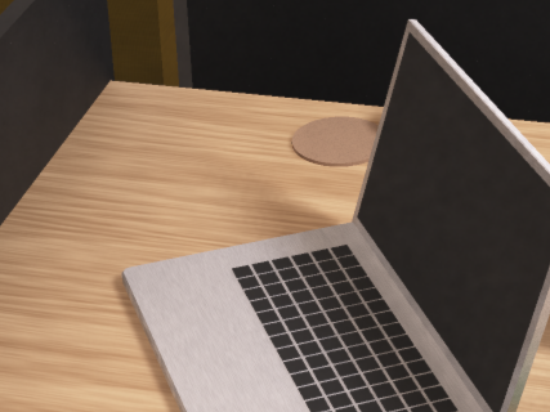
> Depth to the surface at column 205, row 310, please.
around 1.55 m
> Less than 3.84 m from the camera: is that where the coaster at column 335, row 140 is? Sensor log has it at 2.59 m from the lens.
yes
